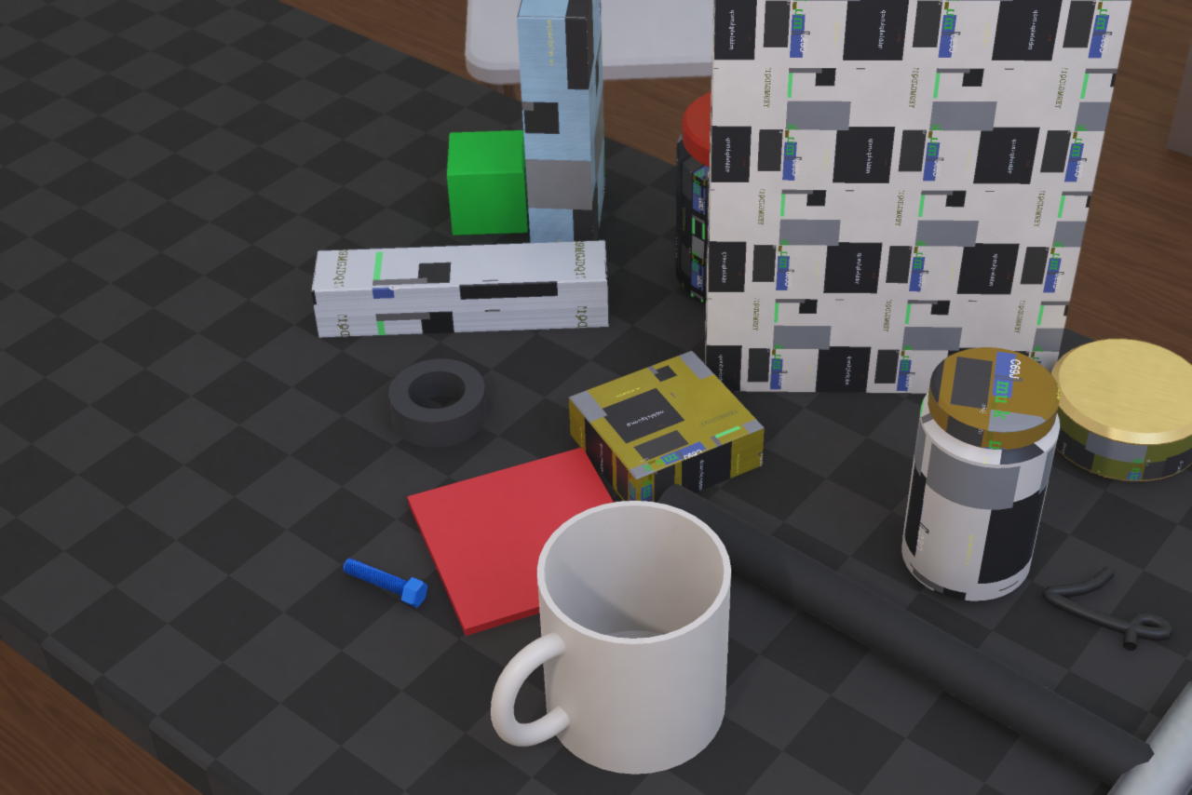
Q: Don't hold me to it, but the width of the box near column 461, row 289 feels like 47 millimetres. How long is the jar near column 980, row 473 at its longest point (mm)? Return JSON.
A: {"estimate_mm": 127}
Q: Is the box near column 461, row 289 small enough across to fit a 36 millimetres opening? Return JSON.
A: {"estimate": false}
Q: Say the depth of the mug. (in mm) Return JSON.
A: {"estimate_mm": 723}
